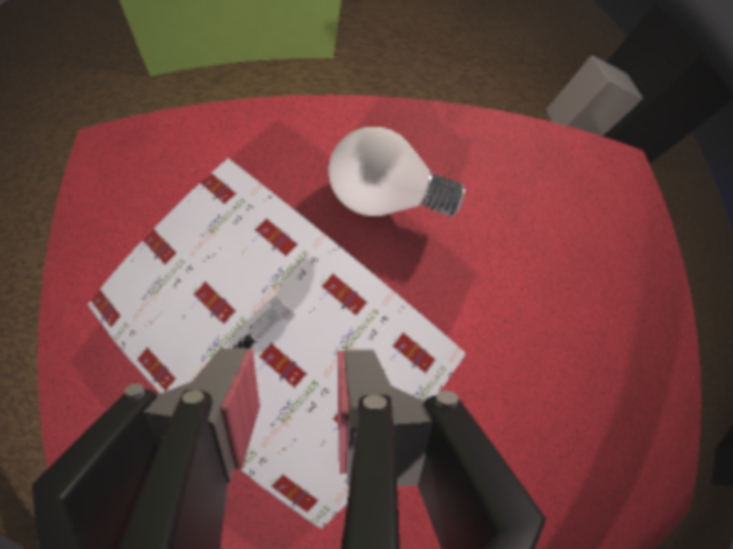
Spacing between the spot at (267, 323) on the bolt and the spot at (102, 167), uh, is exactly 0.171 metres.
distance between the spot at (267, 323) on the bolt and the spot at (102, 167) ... 0.171 metres.
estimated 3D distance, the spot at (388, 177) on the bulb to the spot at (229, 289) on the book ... 0.089 metres.
